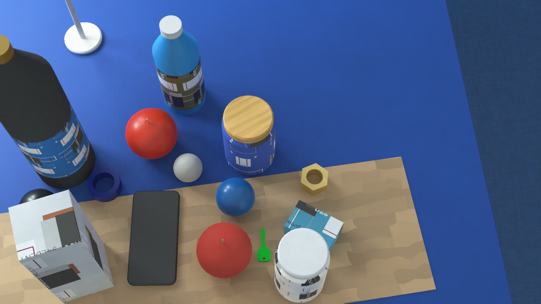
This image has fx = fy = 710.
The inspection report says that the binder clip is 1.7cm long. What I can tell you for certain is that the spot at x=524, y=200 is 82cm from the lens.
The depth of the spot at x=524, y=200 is 82cm.
